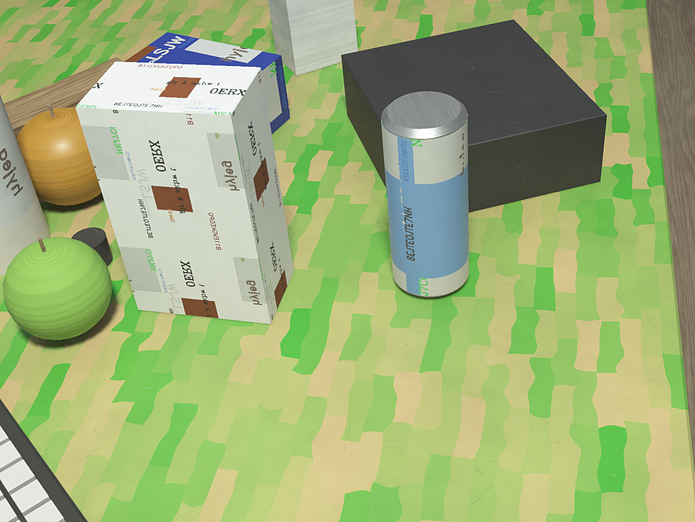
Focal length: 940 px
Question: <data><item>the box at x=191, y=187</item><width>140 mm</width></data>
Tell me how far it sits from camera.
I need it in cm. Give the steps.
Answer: Actual size: about 14.0 cm (from the question)
Endpoints: (106, 207), (279, 178)
Size in the image = sqrt((279 - 106)^2 + (207 - 178)^2) = 175 px
Distance from the camera = focal length * actual size / size in the image = 940 * 14.0 / 175 = 75.2 cm
